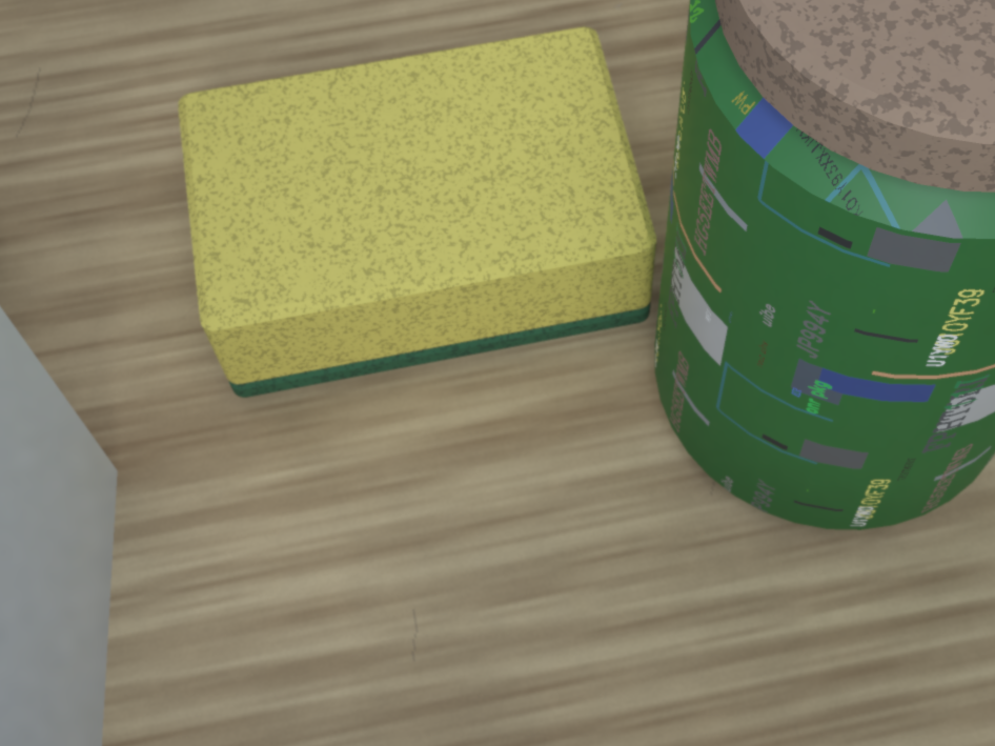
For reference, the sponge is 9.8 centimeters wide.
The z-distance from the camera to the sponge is 31 centimeters.
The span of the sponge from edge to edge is 9.8 centimeters.
